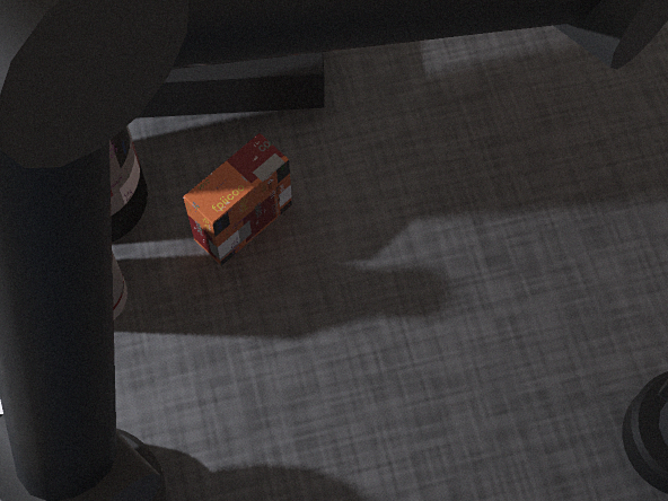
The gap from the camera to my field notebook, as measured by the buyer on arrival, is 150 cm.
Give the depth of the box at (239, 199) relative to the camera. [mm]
820
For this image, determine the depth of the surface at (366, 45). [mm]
489
